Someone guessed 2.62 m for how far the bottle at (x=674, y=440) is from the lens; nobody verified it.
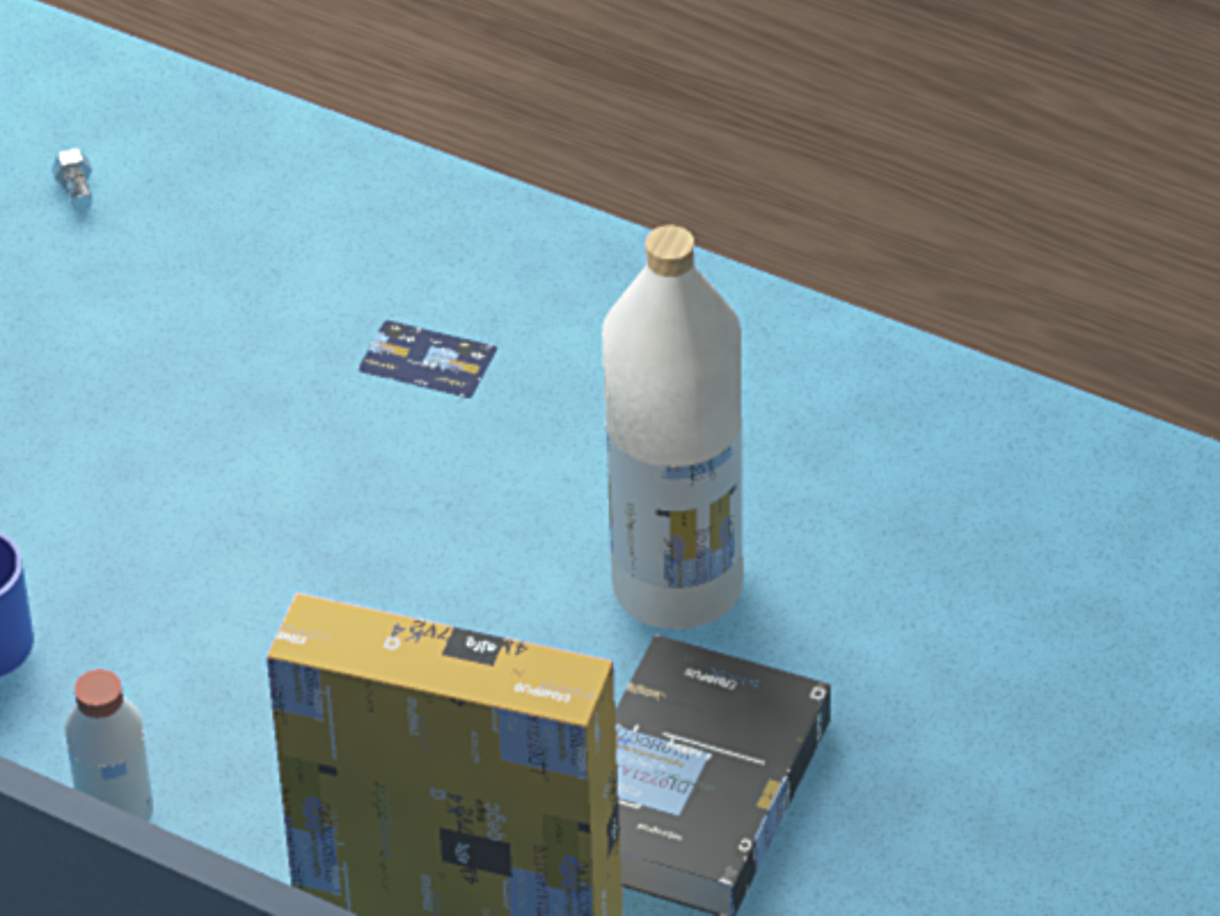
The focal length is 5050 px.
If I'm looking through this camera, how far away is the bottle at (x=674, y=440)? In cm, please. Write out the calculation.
Actual span ≈ 8.5 cm
Opposite edges: (606, 429), (739, 427)
Span in pixels = √((739 - 606)² + (429 - 427)²) = 133 px
Depth = focal length × actual span / span in pixels = 5050 × 8.5 / 133 = 322.7 cm
